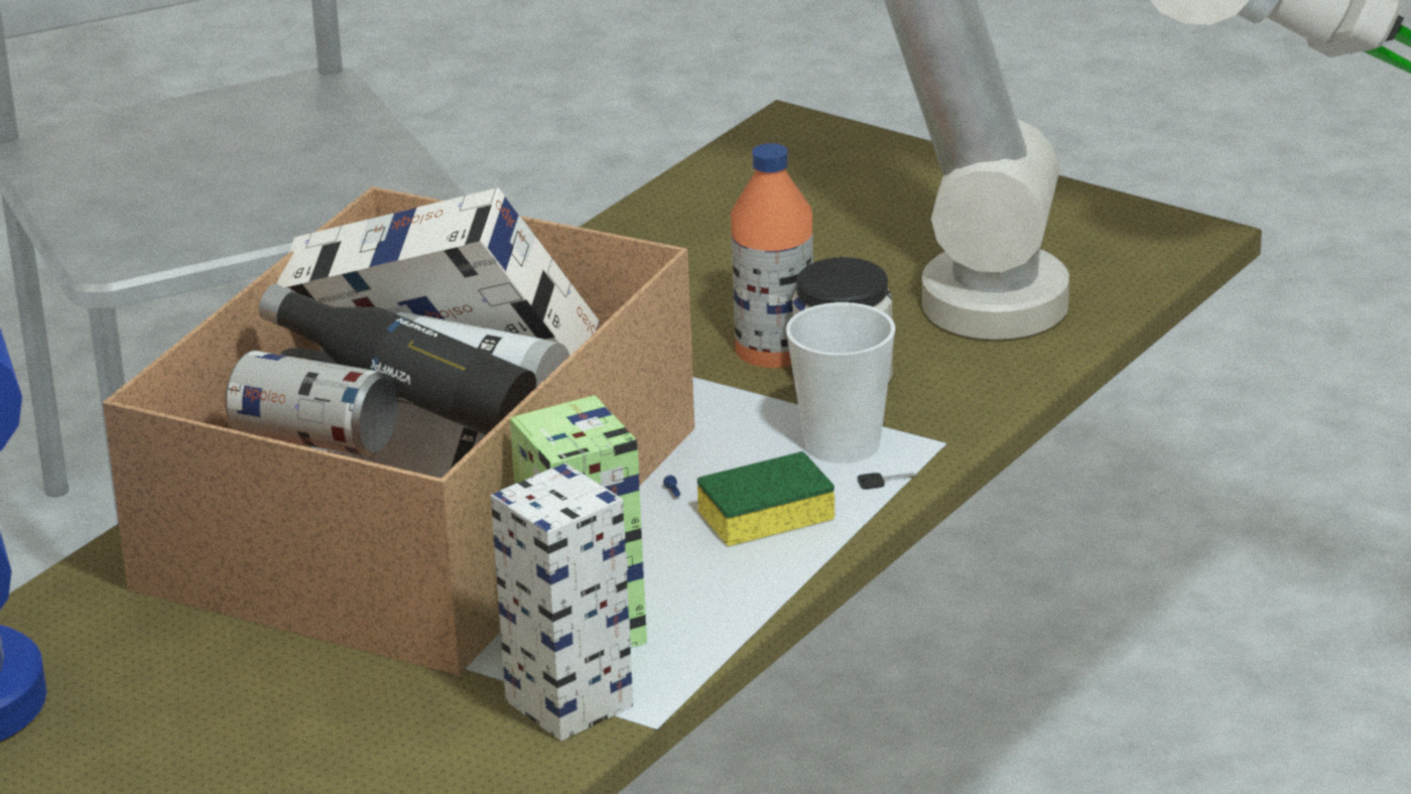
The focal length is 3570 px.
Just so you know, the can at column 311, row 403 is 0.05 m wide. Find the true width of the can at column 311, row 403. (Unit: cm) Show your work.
True span = 5.0 cm (given)
No estimate is needed, so the answer is 5.0 cm.
